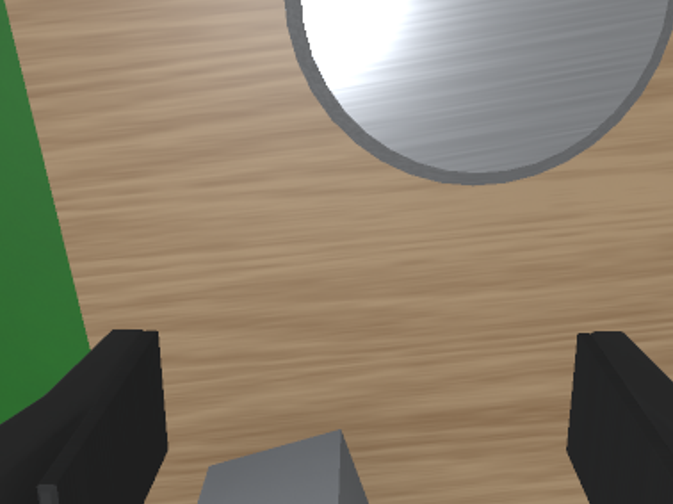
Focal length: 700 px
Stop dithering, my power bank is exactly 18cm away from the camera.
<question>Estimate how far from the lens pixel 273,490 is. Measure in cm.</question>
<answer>20.4</answer>
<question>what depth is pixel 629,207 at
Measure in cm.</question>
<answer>19.3</answer>
